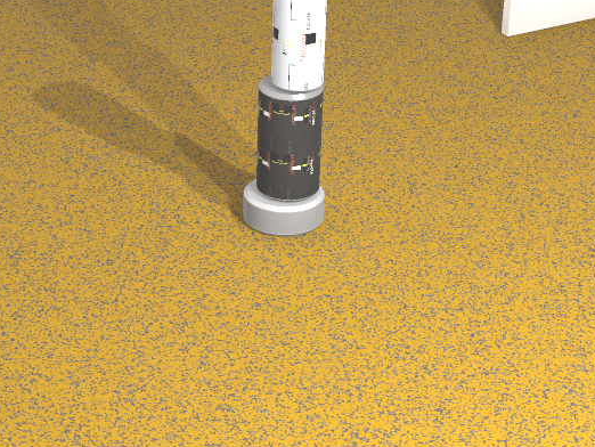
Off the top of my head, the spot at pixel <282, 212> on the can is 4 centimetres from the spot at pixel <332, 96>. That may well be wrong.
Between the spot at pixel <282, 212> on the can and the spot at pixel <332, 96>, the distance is 37 centimetres.
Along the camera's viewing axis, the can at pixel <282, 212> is 189 centimetres out.
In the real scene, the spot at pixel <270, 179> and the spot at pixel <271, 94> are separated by 9 centimetres, point to point.
